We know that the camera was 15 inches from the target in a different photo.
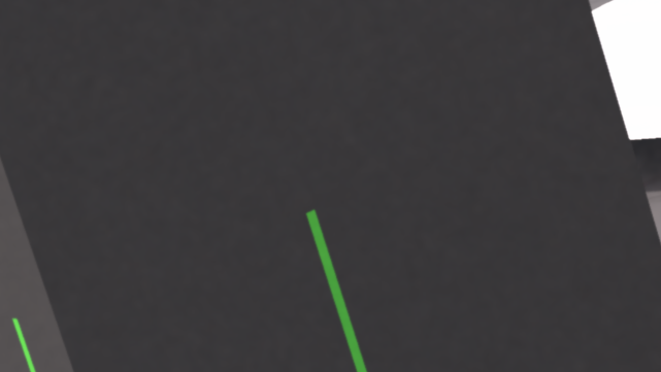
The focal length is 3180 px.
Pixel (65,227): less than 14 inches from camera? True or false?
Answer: False.
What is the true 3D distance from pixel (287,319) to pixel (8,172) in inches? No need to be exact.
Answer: 2 inches.
